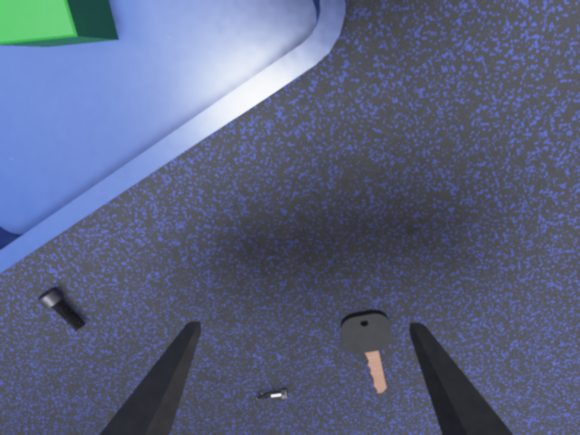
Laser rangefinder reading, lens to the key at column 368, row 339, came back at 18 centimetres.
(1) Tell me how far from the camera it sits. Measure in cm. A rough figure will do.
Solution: 18 centimetres
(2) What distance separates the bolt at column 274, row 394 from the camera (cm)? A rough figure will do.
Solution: 20 centimetres
